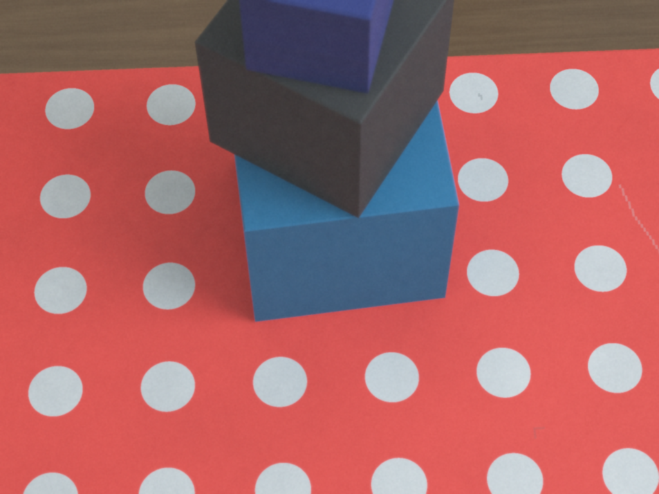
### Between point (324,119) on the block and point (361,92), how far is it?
About 1.1 centimetres.

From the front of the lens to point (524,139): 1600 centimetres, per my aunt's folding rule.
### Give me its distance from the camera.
It looks closer to 44 centimetres, so I'd double-check that 1600 centimetres.

